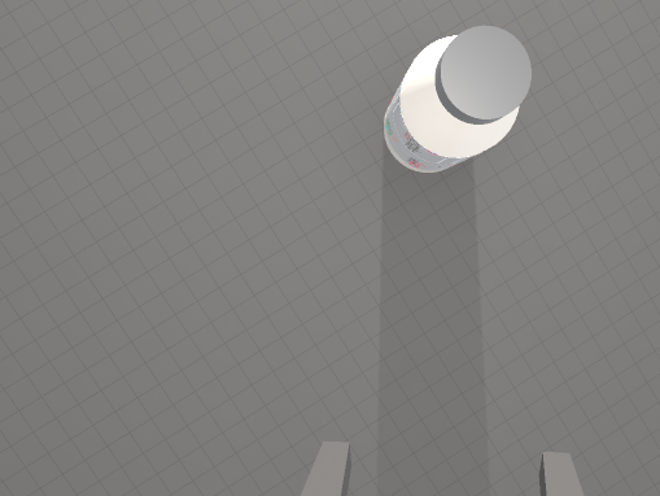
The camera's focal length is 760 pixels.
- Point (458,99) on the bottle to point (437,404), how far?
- 19.2 centimeters.
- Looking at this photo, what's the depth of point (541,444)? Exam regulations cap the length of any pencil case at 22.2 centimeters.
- 38.7 centimeters.
